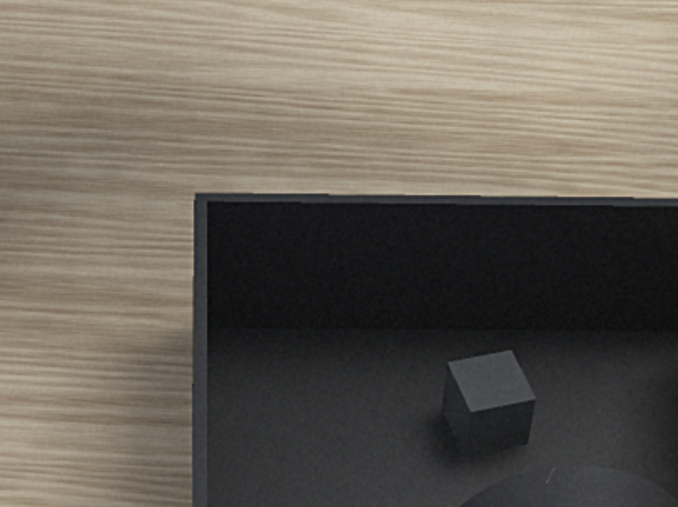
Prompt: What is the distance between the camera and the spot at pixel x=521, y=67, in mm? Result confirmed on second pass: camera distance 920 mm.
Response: 920 mm

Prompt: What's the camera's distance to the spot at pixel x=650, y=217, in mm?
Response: 769 mm

